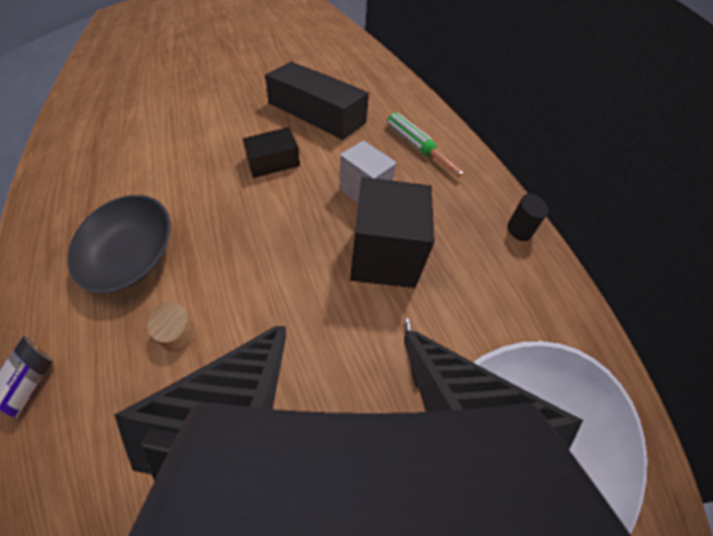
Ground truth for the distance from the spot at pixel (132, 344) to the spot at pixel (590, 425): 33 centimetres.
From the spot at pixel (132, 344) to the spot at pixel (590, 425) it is 33 centimetres.
